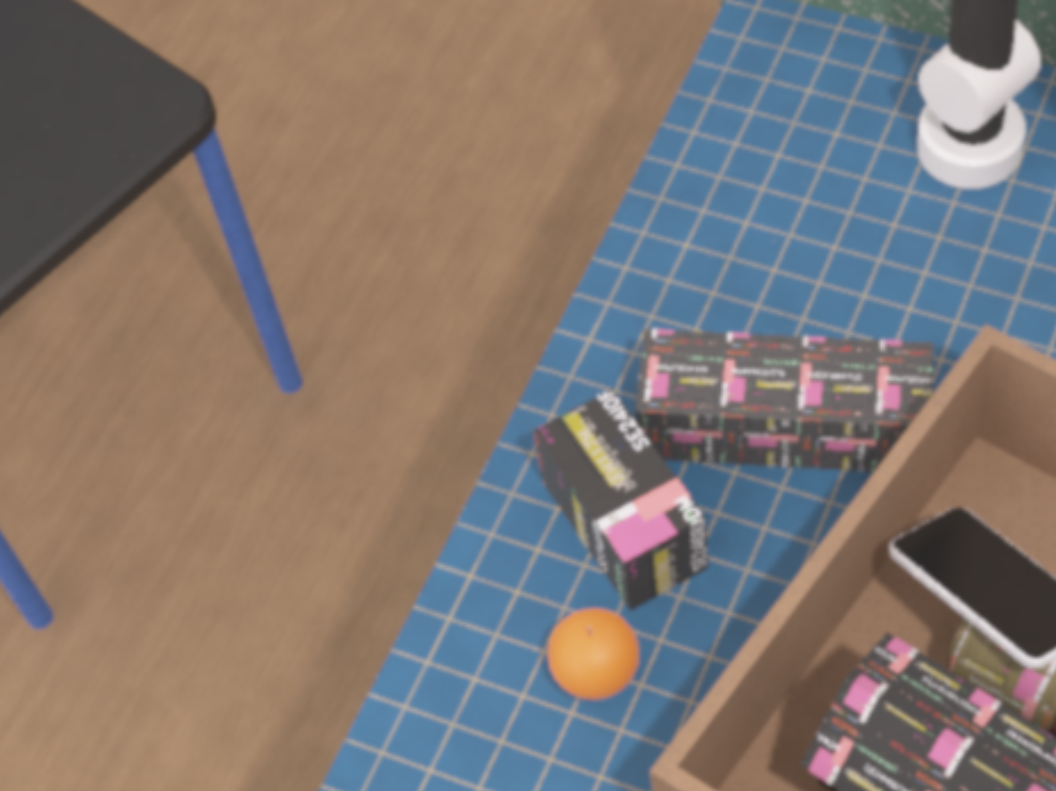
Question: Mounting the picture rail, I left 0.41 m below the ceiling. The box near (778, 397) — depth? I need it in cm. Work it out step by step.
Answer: True span: about 20.0 cm
Opposite edges: (638, 394), (920, 408)
Apparent span = sqrt((920 - 638)^2 + (408 - 394)^2) = 282 px
Focal length: about 2020 px
Depth = focal length * true span / apparent span = 2020 * 20.0 / 282 = 143.3 cm
